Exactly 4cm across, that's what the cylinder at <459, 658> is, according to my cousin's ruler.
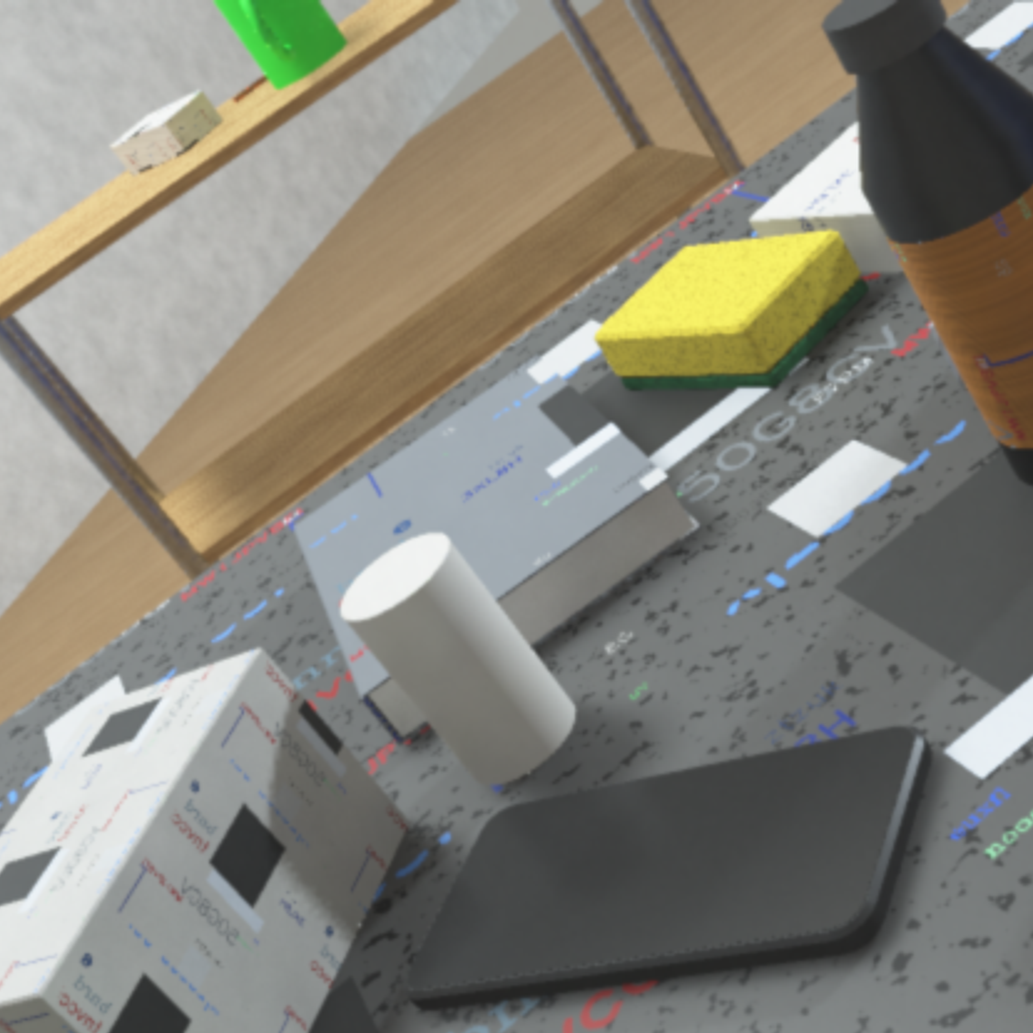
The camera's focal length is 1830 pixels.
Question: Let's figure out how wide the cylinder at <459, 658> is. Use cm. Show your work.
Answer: True span = 4.0 cm (from the question)
Answer: 4.0 cm
